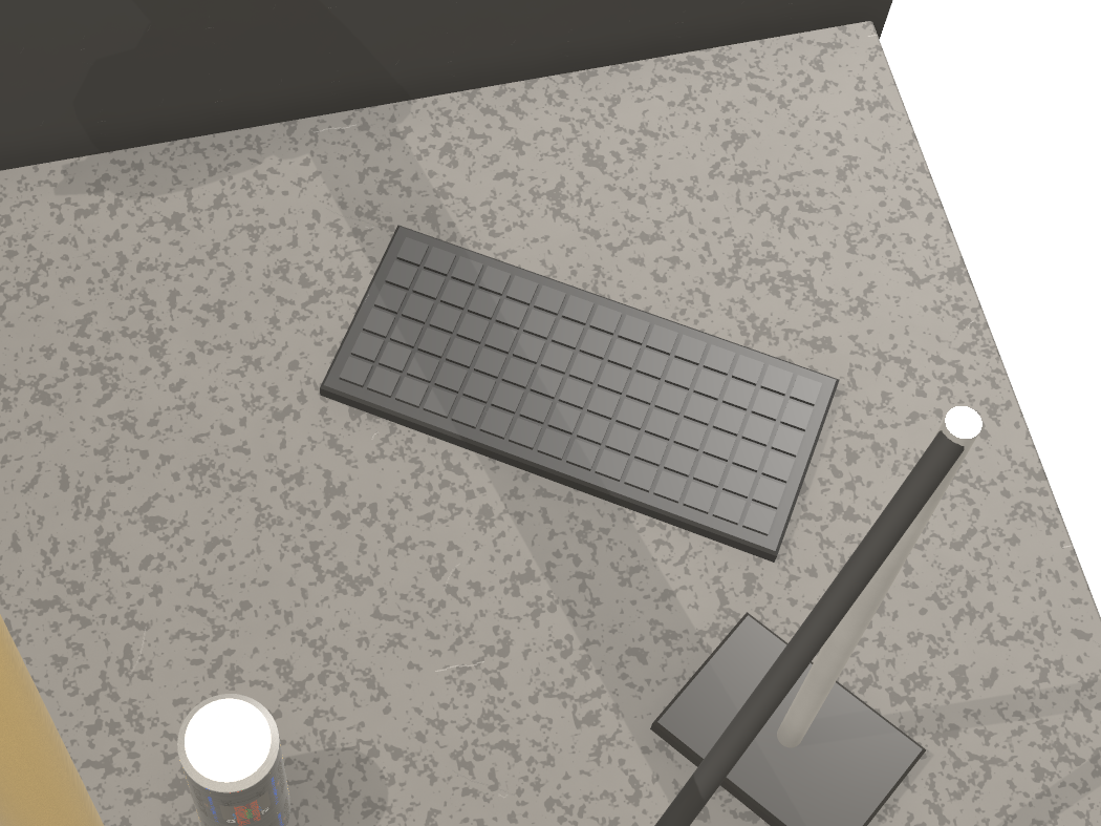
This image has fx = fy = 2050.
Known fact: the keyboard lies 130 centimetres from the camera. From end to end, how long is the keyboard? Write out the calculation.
Depth = 130.0 cm (your figure)
Opposite edges: (358, 306), (806, 471)
Apparent span = sqrt((806 - 358)^2 + (471 - 306)^2) = 477 px
Real span = depth * apparent span / focal length = 130.0 * 477 / 2050 = 30.2 cm
